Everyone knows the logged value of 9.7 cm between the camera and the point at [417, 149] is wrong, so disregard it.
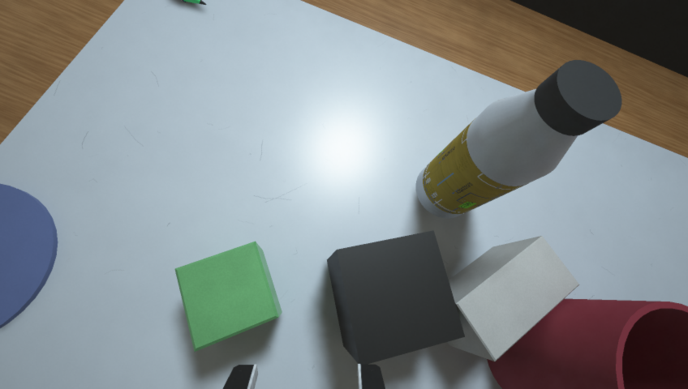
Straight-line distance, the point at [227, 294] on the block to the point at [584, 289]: 27.2 cm.
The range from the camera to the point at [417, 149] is 26.3 cm.
